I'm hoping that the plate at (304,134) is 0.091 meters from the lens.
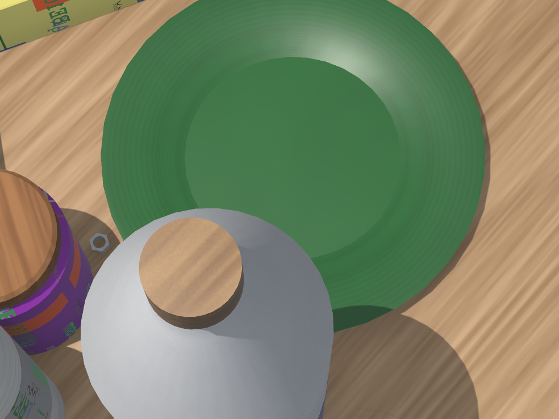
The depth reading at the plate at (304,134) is 0.721 meters.
